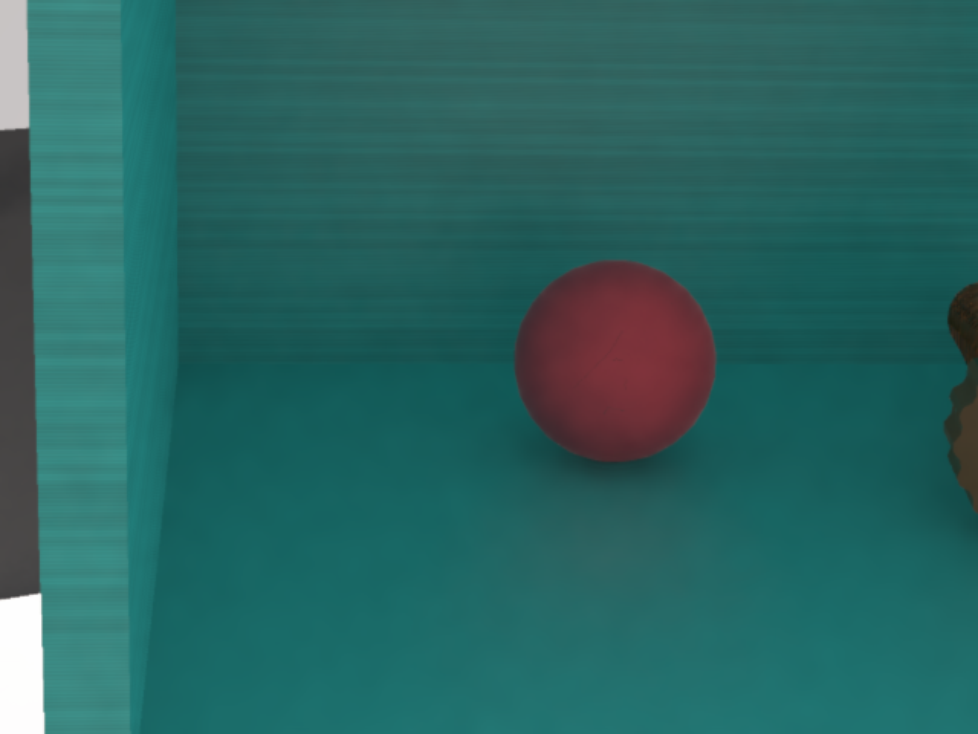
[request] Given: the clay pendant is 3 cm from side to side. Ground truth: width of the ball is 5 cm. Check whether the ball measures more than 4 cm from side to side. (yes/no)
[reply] Yes
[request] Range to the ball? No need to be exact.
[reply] 62 cm
